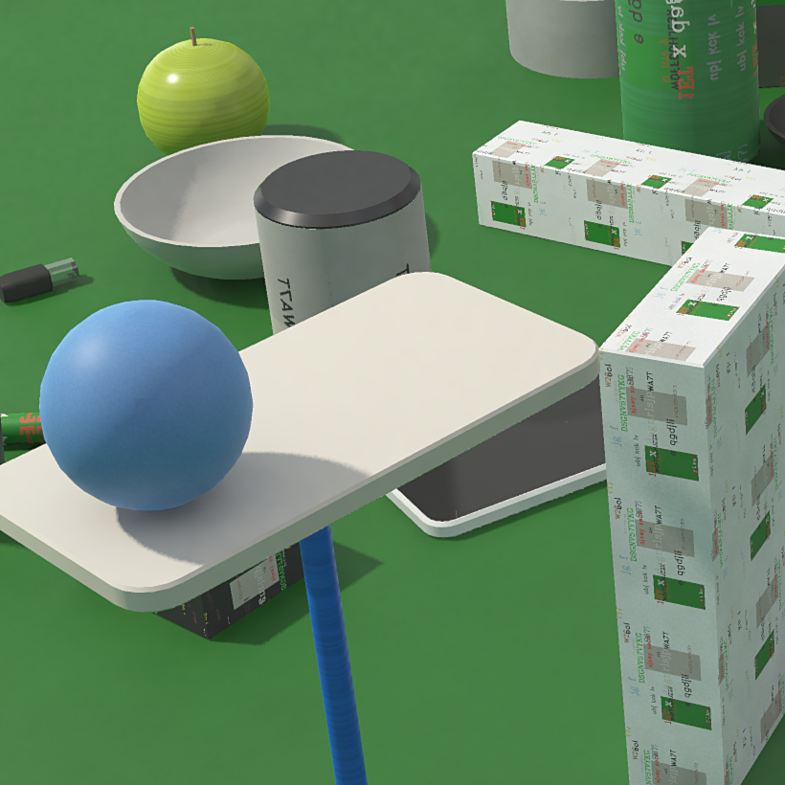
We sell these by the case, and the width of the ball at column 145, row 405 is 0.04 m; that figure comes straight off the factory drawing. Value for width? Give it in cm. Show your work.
True span = 4.0 cm (as stated)
So the width is 4.0 cm.
